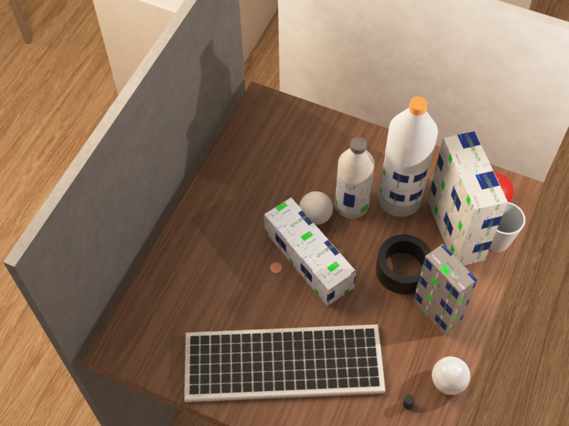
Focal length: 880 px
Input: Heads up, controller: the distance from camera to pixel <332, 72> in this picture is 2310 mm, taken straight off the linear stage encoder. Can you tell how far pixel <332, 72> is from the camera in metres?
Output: 2.31 metres
